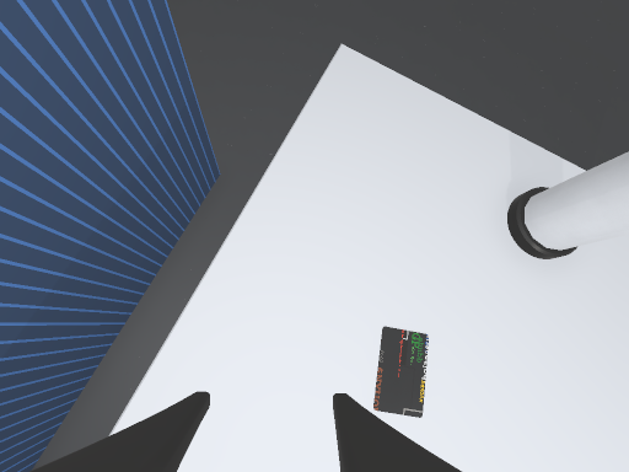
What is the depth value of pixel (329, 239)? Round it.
The camera is 39 cm from pixel (329, 239).
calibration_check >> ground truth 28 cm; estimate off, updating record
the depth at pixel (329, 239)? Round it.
I'll go with the given 28 cm.
